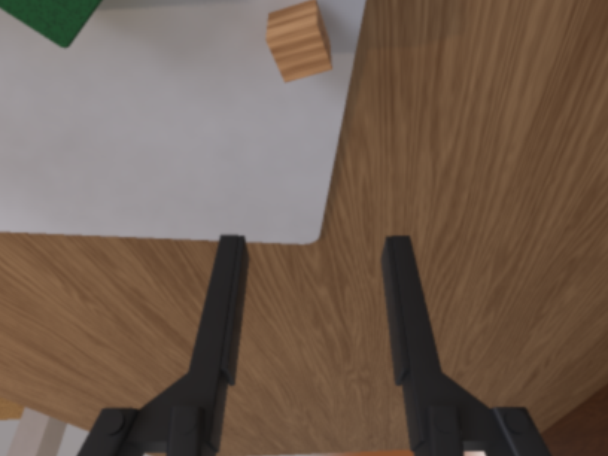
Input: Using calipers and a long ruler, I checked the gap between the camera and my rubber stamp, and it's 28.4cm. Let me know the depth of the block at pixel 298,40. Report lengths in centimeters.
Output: 19.2
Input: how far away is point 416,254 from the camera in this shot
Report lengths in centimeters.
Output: 40
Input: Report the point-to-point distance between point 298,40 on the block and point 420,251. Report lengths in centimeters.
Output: 25.6
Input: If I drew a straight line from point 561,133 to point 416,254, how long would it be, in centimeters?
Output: 16.6
